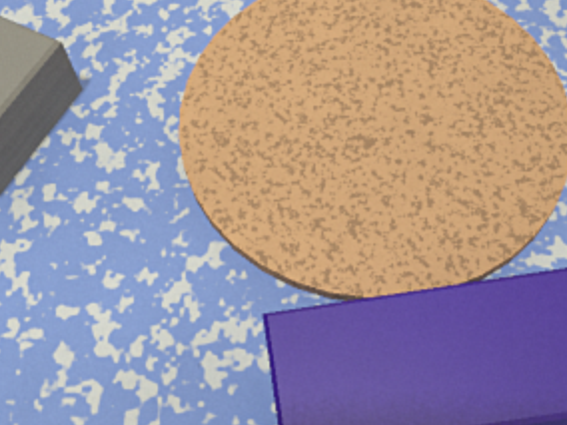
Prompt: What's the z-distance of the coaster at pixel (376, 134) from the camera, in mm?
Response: ~203 mm

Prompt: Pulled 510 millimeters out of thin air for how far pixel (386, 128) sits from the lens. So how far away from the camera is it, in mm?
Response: ~204 mm

